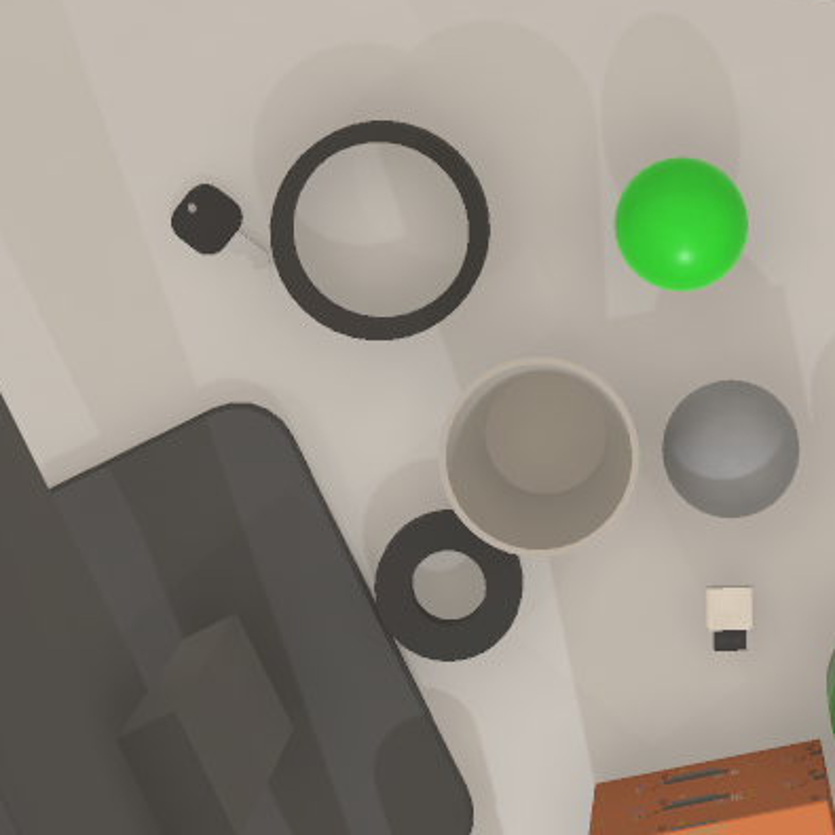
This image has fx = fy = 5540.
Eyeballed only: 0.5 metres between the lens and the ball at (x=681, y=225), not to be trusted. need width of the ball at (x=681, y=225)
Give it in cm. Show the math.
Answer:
Depth ≈ 231.8 cm
Edges: (634, 177), (728, 271)
Apparent size = √((728 - 634)² + (271 - 177)²) = 133 px
Physical size = depth · apparent size / focal length = 231.8 · 133 / 5540 = 5.6 cm
